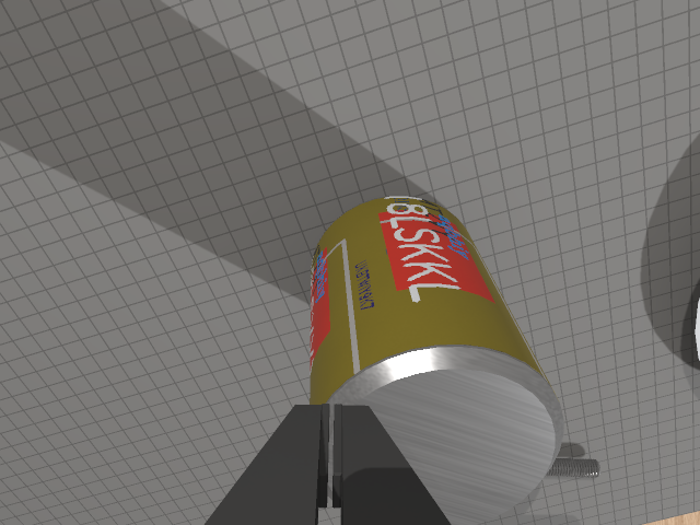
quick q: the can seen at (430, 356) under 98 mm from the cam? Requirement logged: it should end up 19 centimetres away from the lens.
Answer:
Nope
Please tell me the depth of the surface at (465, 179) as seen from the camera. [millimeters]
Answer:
Roughly 238 mm.
